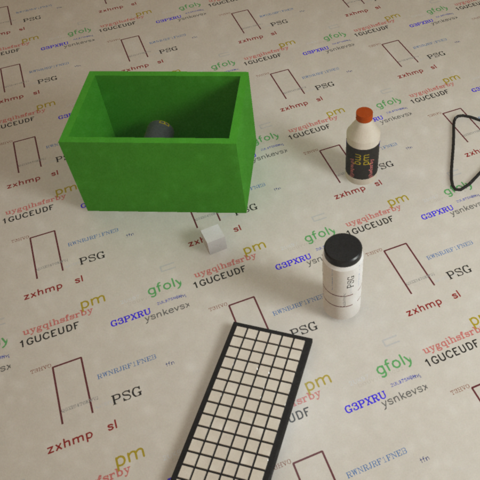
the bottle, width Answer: Roughly 0.06m.
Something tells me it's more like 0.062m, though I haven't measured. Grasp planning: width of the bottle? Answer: Probably around 0.06m.
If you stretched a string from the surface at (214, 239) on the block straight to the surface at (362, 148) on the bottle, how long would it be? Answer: My estimate is 0.313m.
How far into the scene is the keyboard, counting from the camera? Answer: 0.916m from the camera.
